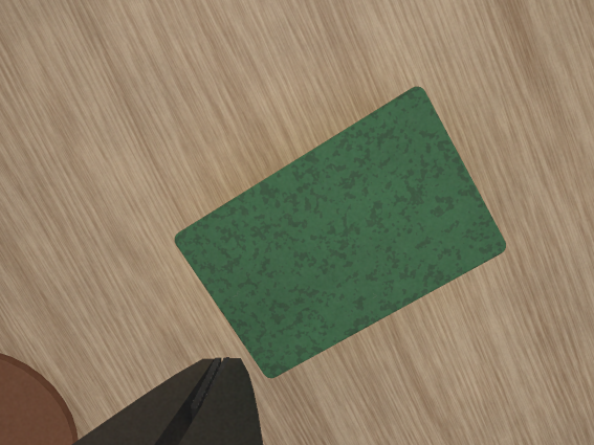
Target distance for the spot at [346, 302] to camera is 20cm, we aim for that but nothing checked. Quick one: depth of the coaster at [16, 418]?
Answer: 20cm
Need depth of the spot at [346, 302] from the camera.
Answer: 14cm
